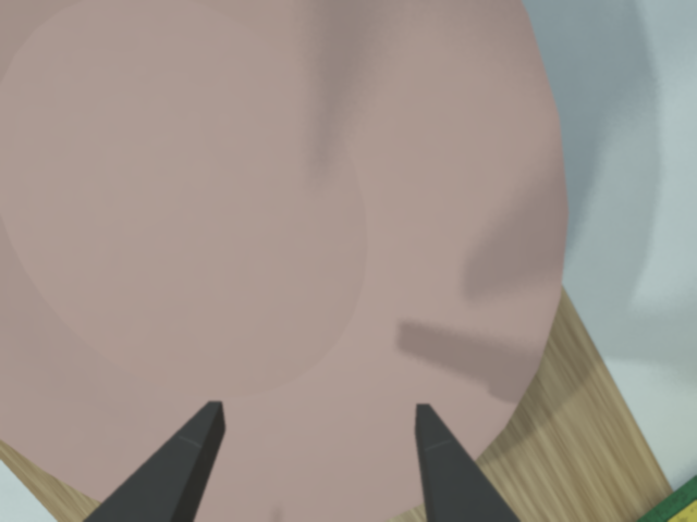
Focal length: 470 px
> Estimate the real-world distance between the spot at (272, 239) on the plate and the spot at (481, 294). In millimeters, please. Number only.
65
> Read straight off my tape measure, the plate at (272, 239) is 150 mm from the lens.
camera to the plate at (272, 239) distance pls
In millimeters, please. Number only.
150
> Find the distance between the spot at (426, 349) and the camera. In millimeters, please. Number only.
141
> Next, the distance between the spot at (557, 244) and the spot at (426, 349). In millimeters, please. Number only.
51
